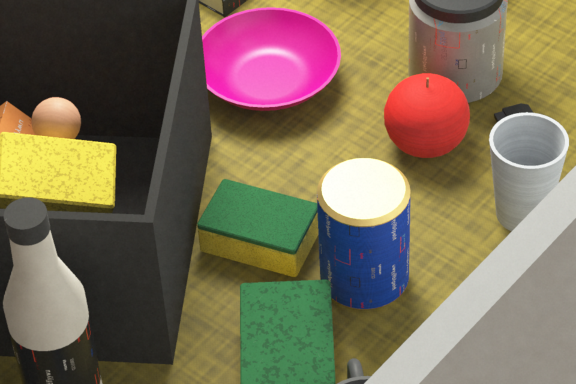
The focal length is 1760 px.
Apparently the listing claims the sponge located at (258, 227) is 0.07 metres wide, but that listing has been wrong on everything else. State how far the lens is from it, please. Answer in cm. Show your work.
Actual span ≈ 6.6 cm
Edges: (248, 264), (268, 190)
Apparent span = √((268 − 248)² + (264 − 190)²) = 77 px
Depth = focal length × actual span / apparent span = 1760 × 6.6 / 77 = 150.9 cm
